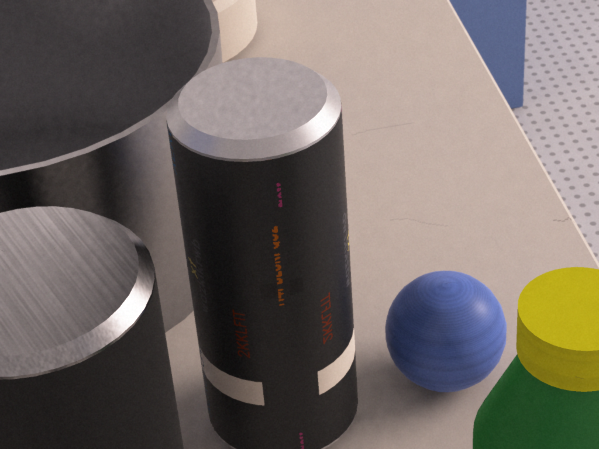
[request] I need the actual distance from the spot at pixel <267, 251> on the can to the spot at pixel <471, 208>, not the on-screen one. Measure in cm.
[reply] 18.5 cm
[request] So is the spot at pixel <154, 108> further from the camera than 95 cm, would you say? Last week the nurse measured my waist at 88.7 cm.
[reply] no
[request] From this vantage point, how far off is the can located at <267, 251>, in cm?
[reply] 44.8 cm
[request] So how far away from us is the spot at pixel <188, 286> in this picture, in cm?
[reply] 56.5 cm
